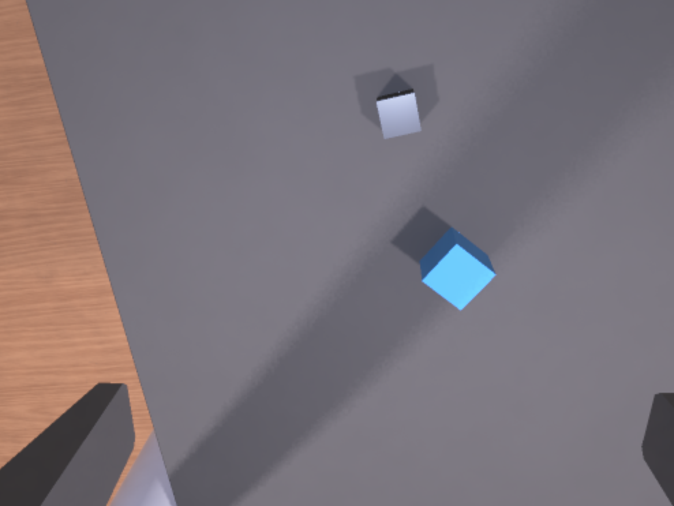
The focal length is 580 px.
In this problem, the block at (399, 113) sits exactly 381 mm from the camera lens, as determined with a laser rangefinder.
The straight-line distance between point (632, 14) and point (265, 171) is 264 mm.
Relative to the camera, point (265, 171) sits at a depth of 429 mm.
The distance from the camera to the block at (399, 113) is 381 mm.
